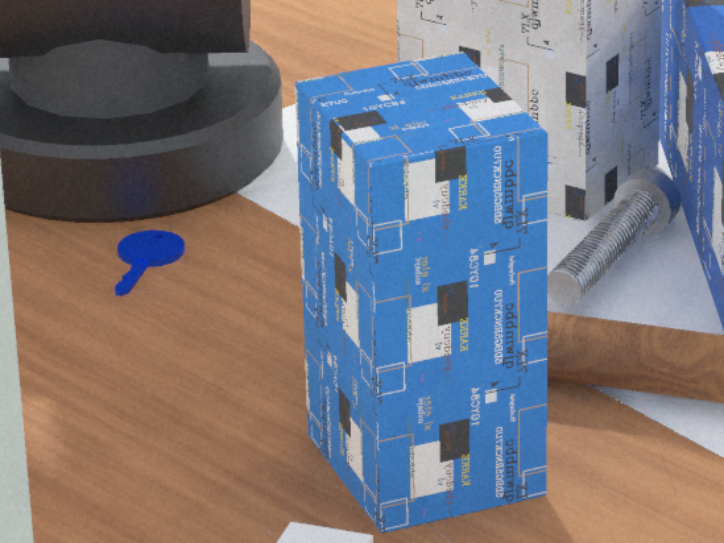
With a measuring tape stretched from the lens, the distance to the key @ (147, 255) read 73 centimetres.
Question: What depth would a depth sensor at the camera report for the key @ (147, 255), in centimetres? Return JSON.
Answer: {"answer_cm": 73}

